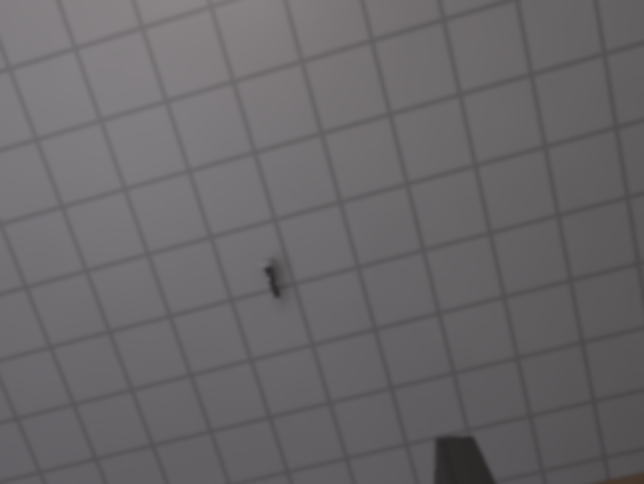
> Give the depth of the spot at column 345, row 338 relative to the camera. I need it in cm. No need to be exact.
33
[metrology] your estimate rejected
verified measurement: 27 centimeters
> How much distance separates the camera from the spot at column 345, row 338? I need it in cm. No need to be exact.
27
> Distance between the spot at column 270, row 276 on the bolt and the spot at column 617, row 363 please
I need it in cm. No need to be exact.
20
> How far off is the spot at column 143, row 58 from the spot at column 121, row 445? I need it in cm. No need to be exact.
22
